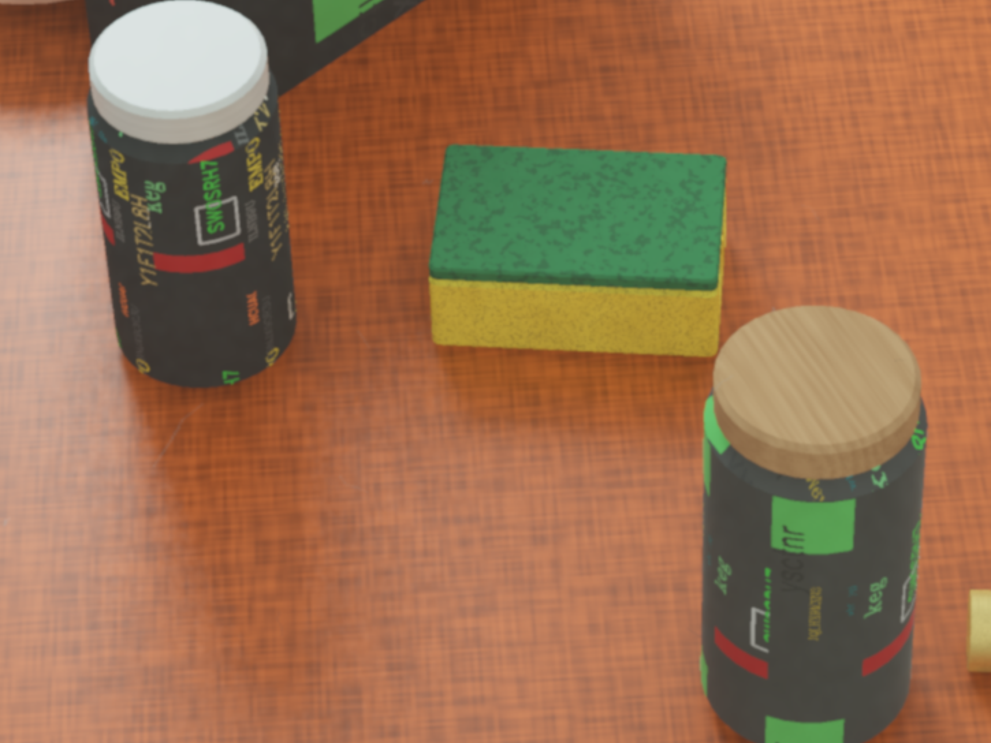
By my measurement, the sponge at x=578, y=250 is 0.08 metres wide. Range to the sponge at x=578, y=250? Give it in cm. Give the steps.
Real span ≈ 8.0 cm (given)
Opposite edges: (433, 243), (724, 256)
Span in pixels = sqrt((724 - 433)^2 + (256 - 243)^2) = 291 px
Focal length ≈ 4080 px
Distance from the camera = focal length * real span / span in pixels = 4080 * 8.0 / 291 = 112.2 cm
